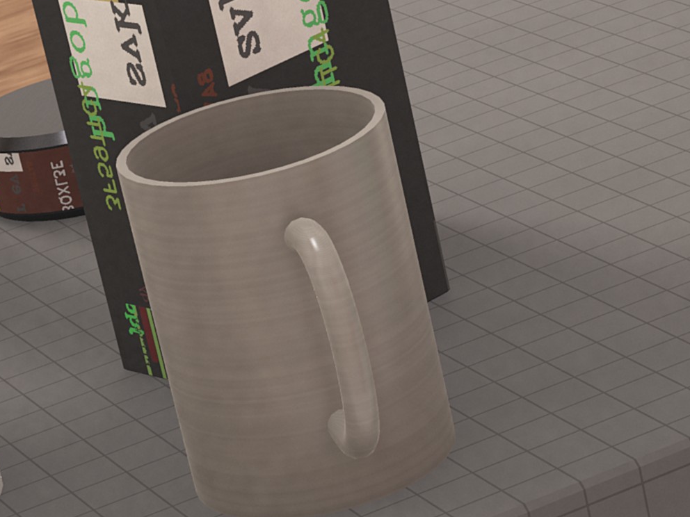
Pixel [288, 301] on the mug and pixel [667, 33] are 436 mm apart.
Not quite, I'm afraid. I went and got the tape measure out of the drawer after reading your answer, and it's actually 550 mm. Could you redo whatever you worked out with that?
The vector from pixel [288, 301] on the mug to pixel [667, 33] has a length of 550 mm.
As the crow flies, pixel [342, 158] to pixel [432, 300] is 230 mm.
